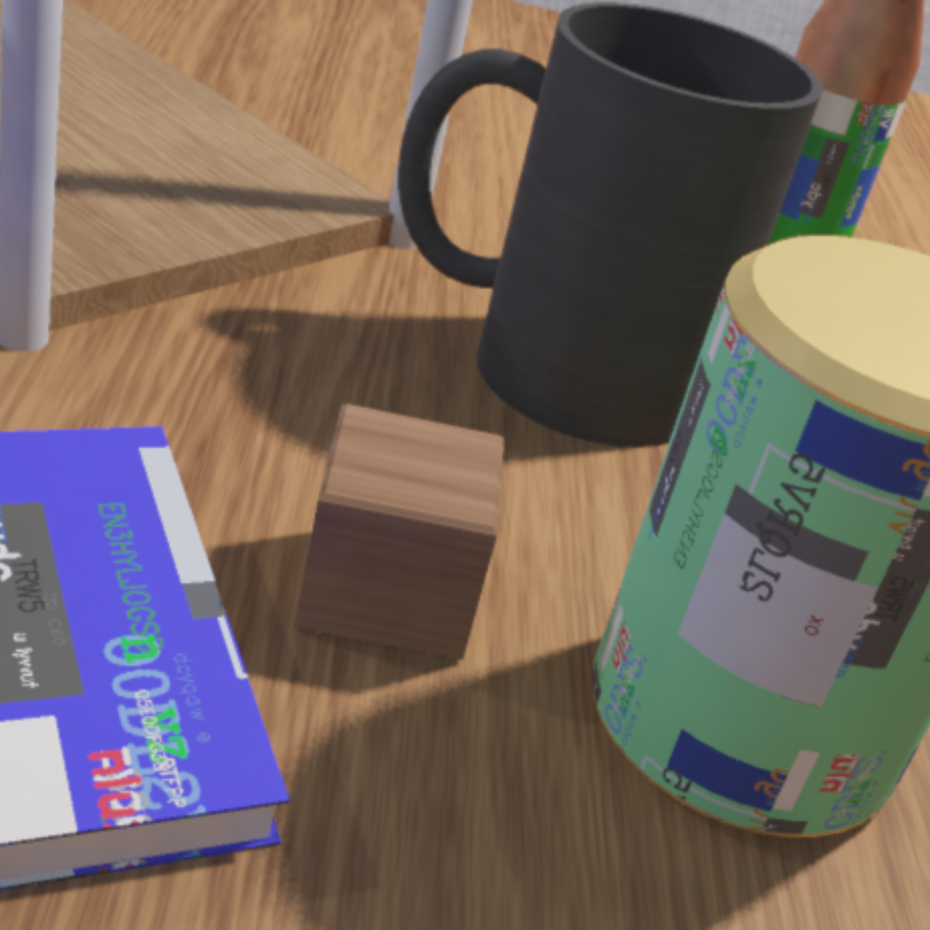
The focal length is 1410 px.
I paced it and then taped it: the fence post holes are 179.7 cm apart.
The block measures 3.9 cm across.
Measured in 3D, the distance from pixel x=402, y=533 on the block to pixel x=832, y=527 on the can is 9.6 cm.
